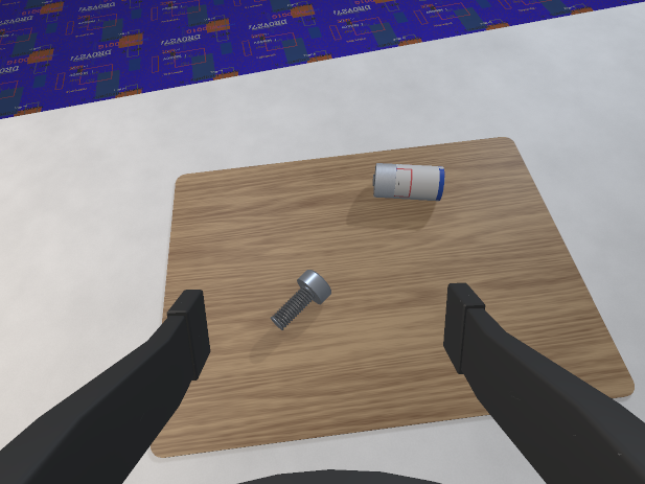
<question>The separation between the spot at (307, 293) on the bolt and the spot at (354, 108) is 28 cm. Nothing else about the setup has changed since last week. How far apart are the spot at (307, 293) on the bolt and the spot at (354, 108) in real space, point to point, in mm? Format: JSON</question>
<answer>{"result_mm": 280}</answer>
